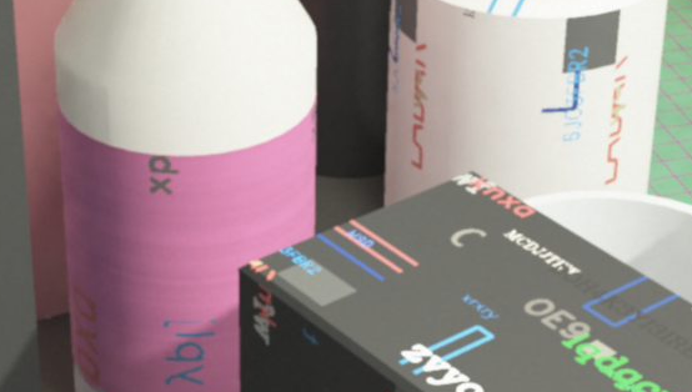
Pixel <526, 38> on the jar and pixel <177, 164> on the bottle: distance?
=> 4.4in
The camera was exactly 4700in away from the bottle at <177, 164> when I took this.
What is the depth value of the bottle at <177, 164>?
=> Roughly 18.3in. The 4700in figure must have the wrong number or unit.
